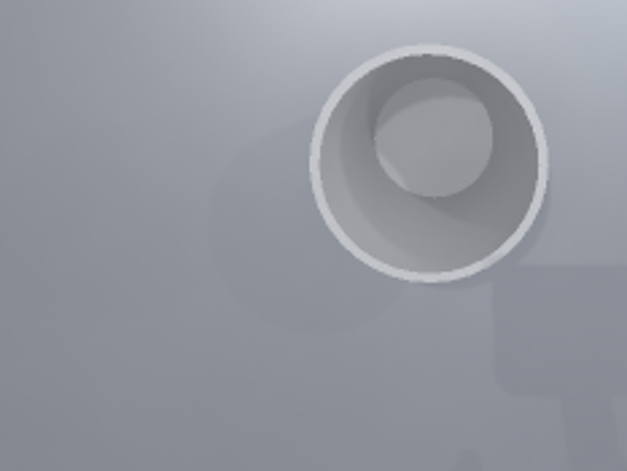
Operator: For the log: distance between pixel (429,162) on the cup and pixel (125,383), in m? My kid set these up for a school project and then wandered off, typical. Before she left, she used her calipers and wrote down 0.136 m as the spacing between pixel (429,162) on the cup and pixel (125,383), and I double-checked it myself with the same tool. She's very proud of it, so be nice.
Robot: 0.136
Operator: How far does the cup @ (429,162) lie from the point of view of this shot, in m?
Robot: 0.35
